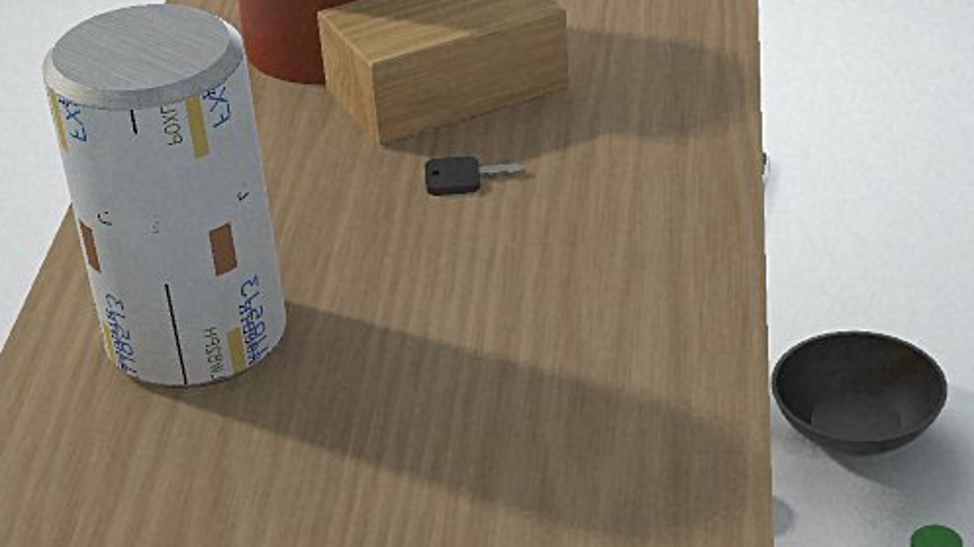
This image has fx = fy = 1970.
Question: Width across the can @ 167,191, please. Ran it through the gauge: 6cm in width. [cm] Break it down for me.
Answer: Physical span ≈ 6.0 cm (your figure)
Answer: 6.0 cm
